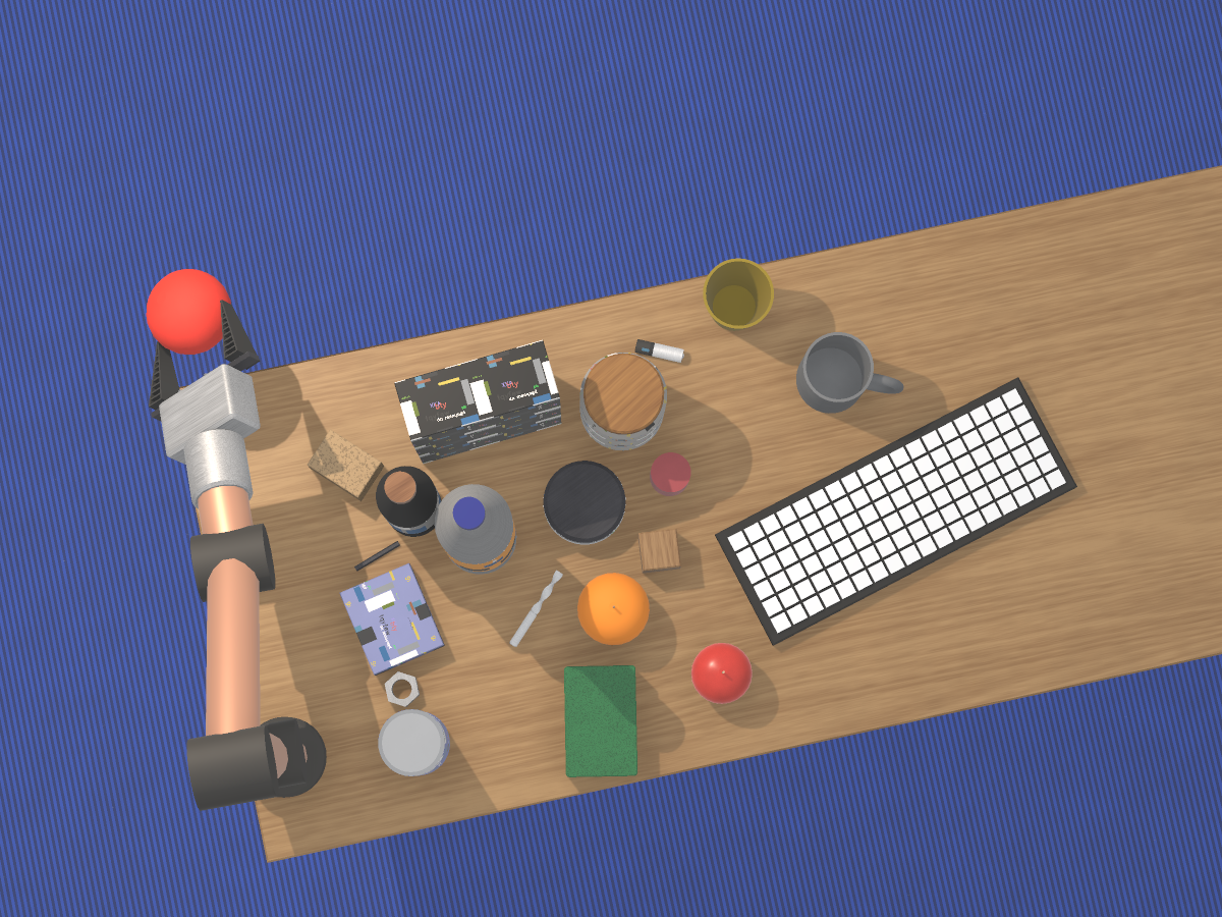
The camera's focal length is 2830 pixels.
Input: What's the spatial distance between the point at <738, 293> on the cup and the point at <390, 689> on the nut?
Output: 0.55 meters
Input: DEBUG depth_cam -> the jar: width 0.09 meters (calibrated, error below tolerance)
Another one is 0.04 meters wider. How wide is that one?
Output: 0.13 meters
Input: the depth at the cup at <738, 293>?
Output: 3.13 meters
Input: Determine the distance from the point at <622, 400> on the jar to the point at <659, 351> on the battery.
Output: 0.15 meters
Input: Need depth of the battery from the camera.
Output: 3.11 meters
